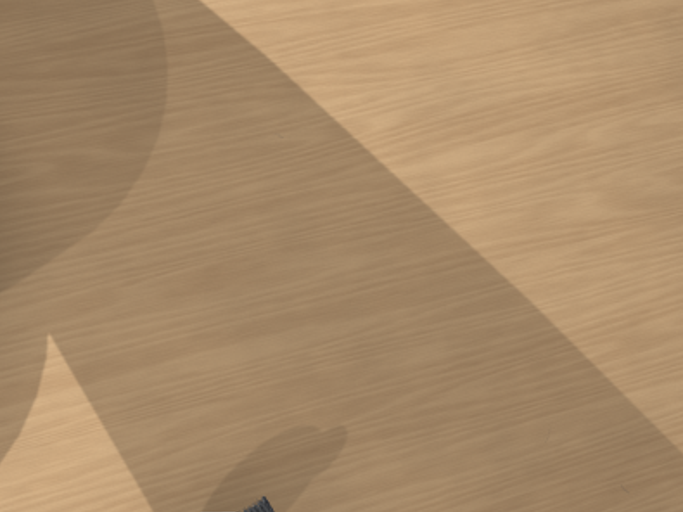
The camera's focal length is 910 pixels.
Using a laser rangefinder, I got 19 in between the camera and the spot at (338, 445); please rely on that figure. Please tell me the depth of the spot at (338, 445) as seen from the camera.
It's 19 in.
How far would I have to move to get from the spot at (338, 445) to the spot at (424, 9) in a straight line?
10.1 in
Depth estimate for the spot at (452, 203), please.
That's 20.5 in.
